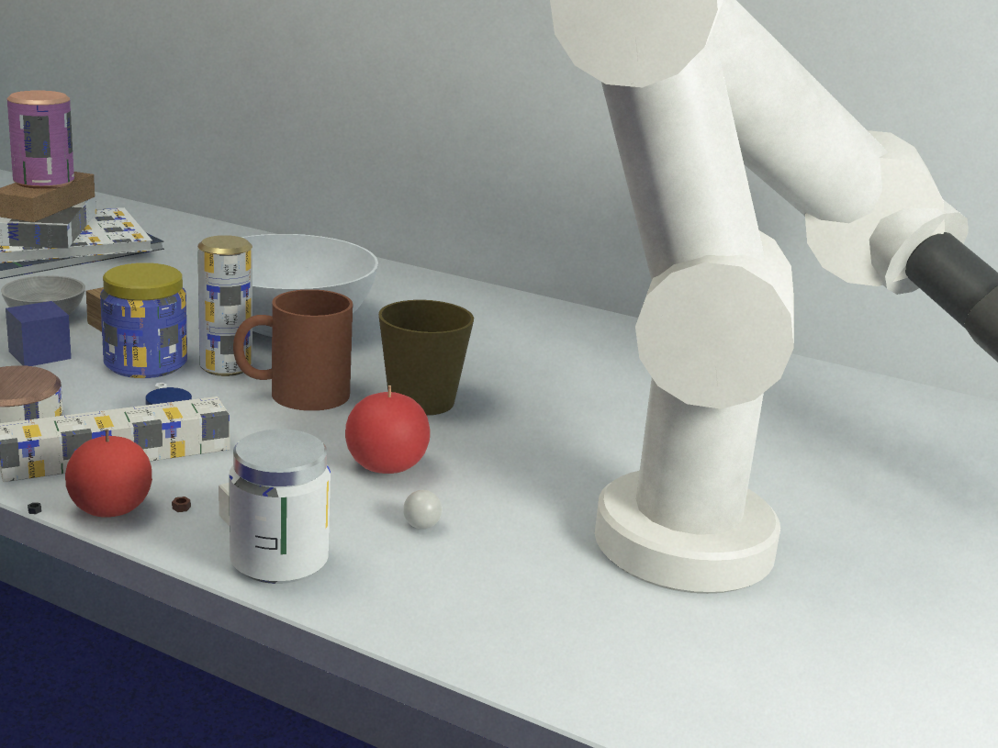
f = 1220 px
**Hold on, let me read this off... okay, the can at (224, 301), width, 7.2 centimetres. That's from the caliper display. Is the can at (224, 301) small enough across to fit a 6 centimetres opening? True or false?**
False

